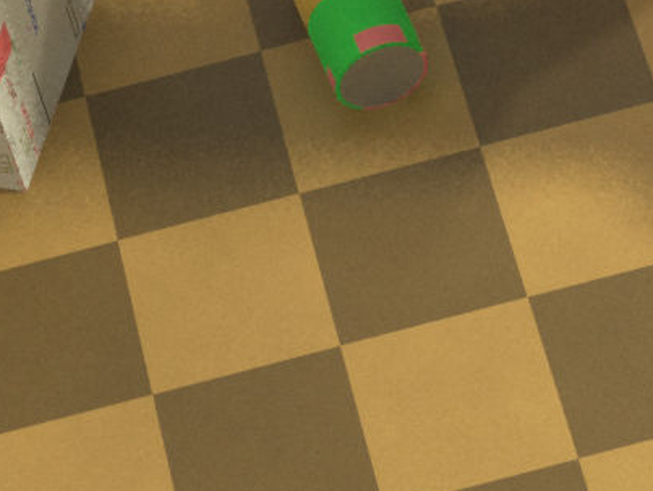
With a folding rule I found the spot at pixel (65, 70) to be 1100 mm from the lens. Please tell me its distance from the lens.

1100 mm

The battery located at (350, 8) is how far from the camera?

approximately 1062 mm

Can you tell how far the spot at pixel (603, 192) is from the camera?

approximately 1048 mm

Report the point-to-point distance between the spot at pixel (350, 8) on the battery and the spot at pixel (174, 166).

approximately 82 mm

